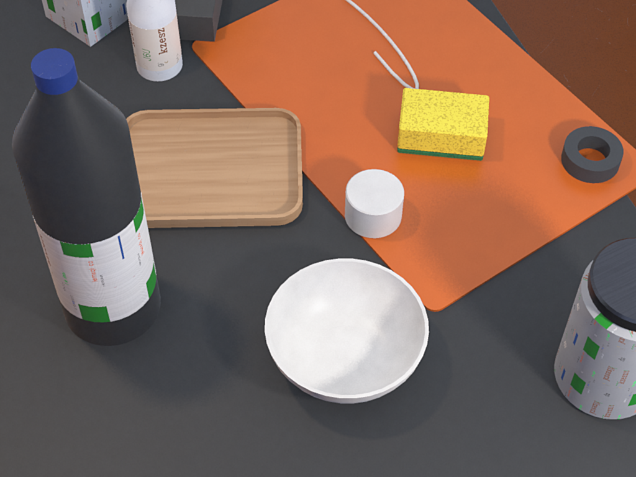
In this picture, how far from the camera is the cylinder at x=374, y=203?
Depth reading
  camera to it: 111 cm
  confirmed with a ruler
111 cm
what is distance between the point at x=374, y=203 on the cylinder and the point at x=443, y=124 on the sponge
12 cm
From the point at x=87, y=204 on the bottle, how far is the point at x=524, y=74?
56 cm
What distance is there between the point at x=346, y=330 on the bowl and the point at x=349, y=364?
4 cm
